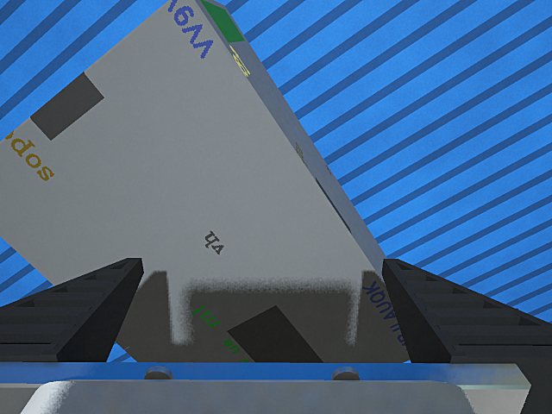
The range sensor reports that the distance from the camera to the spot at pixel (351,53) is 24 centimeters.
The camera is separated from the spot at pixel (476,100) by 25 centimeters.
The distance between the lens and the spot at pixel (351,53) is 24 centimeters.
